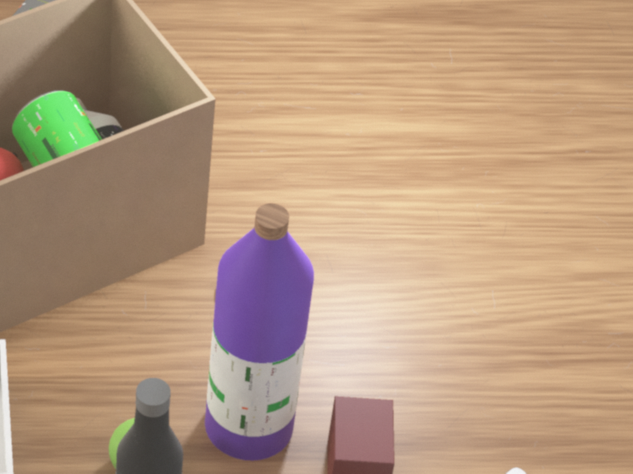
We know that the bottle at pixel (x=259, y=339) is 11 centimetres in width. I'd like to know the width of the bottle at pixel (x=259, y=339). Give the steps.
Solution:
True size = 11.0 cm (from the question)
Answer: 11.0 cm
